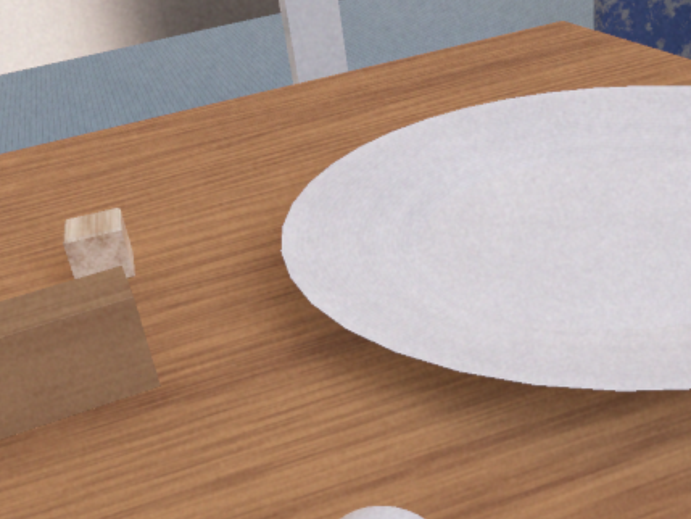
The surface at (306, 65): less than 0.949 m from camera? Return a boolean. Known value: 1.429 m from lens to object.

False

